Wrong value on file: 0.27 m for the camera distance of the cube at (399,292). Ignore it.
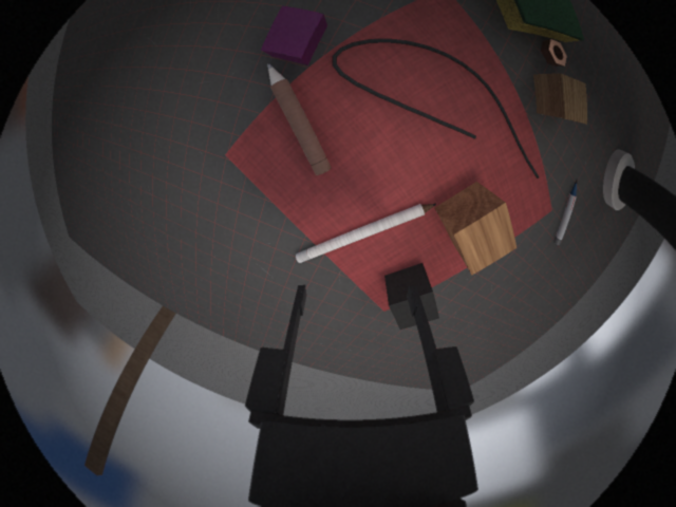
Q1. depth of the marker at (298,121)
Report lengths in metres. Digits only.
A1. 0.146

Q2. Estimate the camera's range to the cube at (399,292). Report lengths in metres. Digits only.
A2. 0.213

